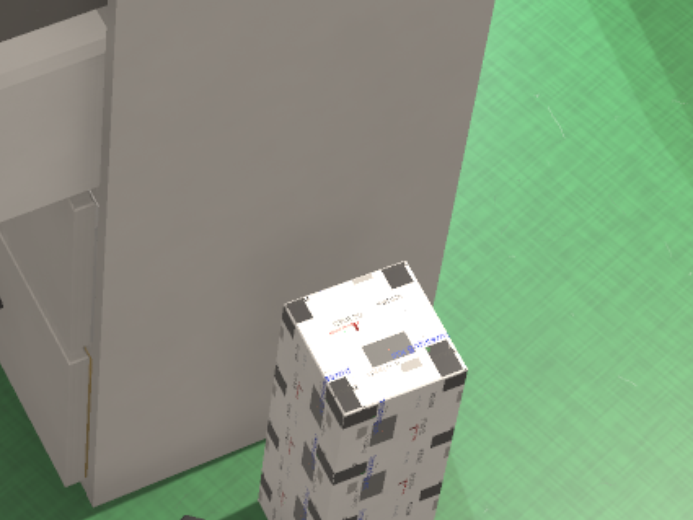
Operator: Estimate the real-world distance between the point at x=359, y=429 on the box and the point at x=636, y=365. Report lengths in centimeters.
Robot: 31cm
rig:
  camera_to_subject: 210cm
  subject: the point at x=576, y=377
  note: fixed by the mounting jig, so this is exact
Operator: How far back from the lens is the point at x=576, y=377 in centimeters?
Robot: 210cm
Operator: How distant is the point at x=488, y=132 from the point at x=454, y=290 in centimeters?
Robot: 13cm
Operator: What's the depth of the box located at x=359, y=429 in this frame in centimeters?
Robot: 183cm
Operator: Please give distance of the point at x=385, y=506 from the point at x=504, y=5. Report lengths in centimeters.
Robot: 47cm
